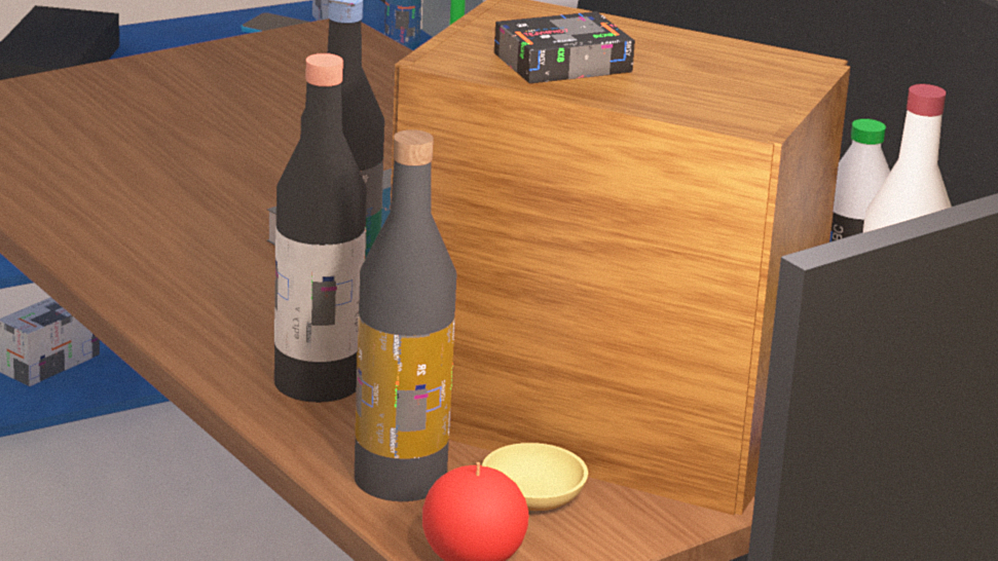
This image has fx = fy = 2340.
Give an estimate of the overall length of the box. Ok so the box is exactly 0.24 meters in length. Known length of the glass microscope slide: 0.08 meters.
It's 0.24 meters.

